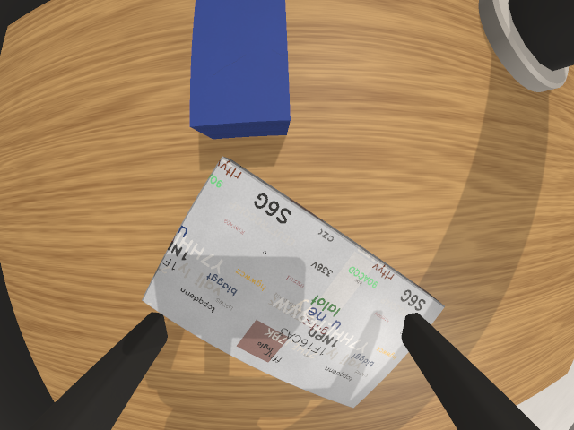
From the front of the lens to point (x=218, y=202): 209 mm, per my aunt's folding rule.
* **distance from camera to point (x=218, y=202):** 209 mm
